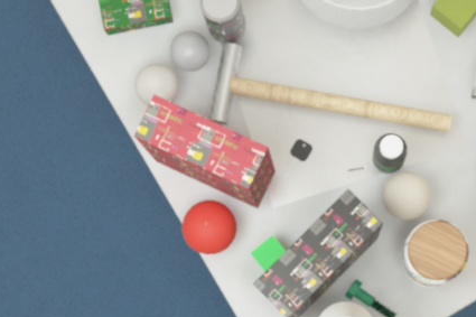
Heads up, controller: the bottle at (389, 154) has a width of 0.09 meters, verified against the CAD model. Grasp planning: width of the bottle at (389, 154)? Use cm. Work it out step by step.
Actual span ≈ 9.0 cm (your figure)
No estimate is needed, so the answer is 9.0 cm.
